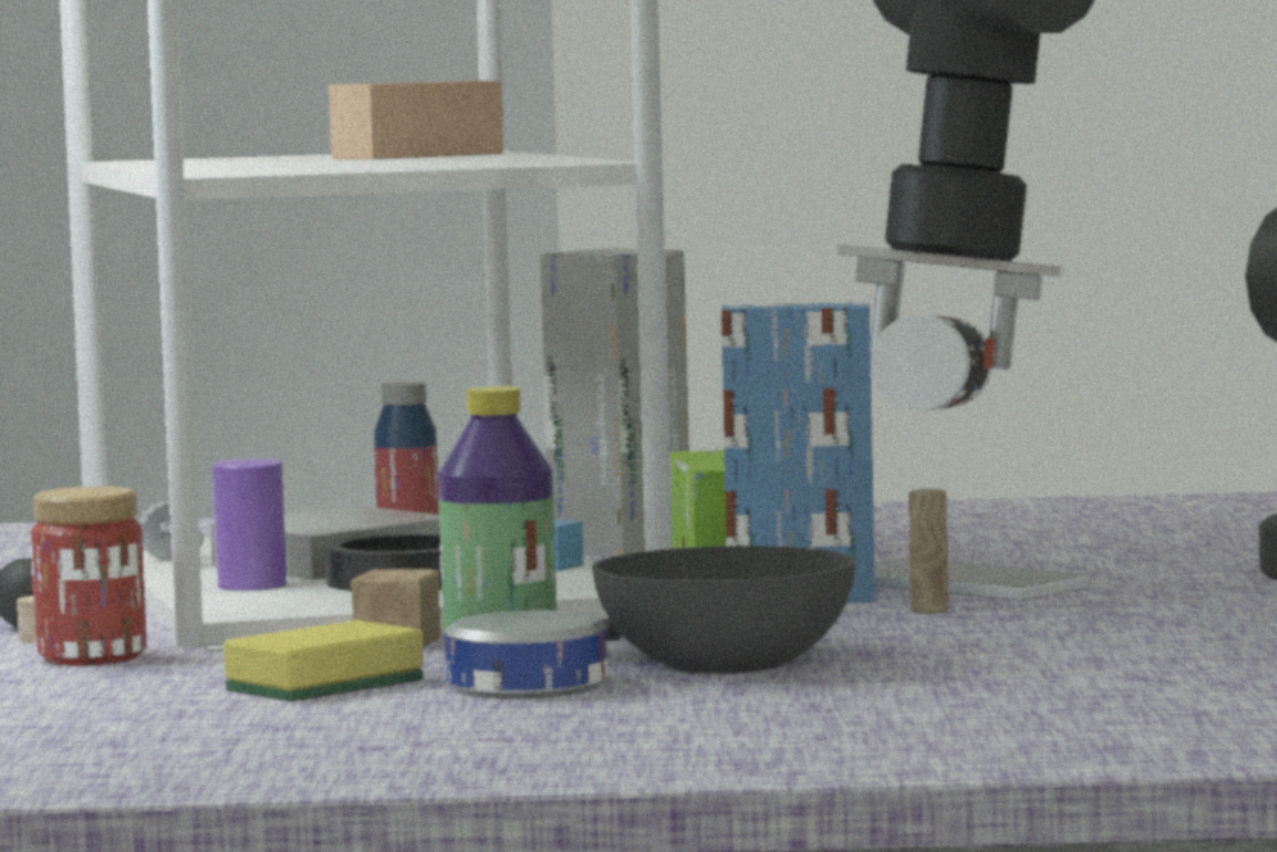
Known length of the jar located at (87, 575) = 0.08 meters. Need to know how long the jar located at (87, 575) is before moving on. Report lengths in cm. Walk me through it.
Actual span = 8.0 cm (given)
So the length is 8.0 cm.
